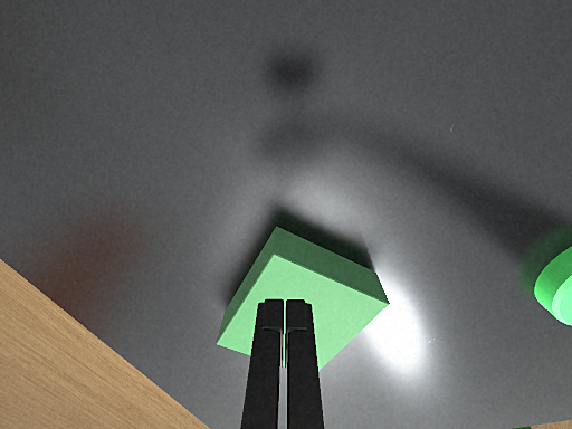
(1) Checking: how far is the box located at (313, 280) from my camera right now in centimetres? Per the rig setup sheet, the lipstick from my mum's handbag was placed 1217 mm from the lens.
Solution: Estimated at 17.5 cm.
